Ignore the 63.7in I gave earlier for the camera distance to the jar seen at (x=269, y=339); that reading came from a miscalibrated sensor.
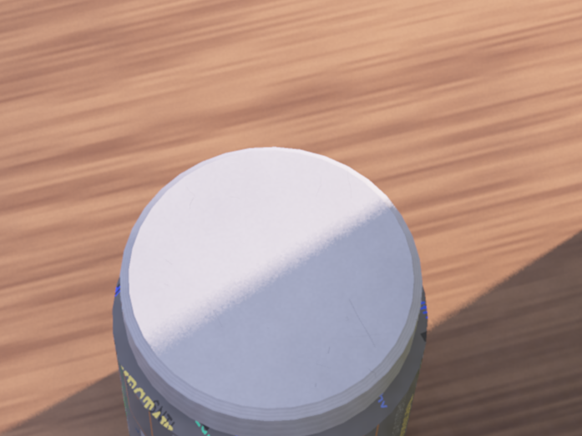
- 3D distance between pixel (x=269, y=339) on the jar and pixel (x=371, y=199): 1.6in
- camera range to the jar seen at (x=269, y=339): 14.4in
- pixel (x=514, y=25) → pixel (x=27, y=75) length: 5.6in
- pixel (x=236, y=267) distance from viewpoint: 14.7in
